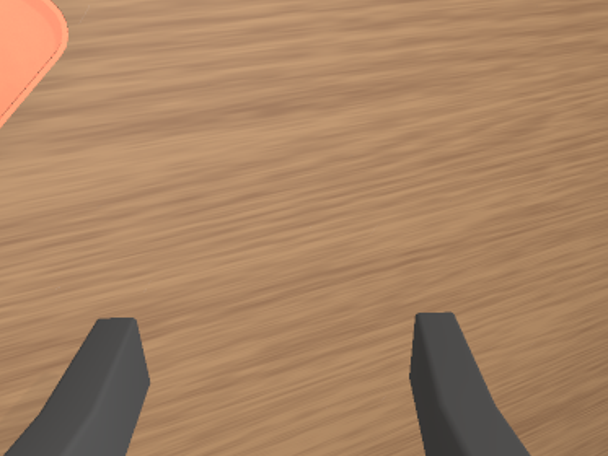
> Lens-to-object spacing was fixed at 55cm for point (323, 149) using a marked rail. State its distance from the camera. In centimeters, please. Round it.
55
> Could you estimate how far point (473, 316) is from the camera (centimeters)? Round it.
72
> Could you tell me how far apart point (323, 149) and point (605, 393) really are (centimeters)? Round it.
69
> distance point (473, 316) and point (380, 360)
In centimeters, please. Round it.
14
